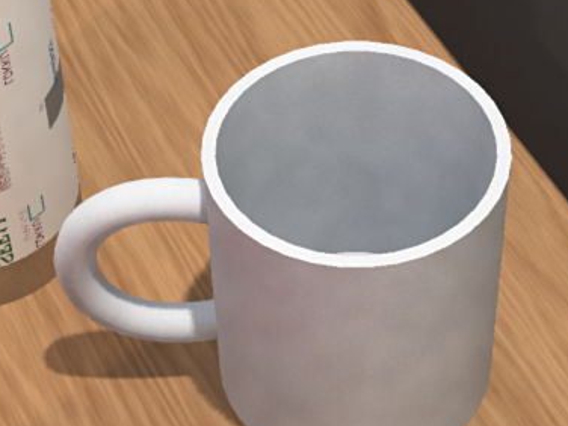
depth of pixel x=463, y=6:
67 cm
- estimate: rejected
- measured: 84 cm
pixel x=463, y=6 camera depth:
84 cm
